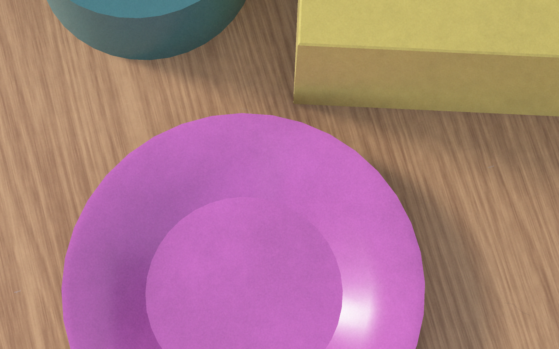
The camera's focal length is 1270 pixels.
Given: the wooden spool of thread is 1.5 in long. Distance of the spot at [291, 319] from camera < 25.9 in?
Yep
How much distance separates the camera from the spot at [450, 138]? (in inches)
21.5 in
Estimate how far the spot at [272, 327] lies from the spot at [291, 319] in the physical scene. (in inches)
0.3 in
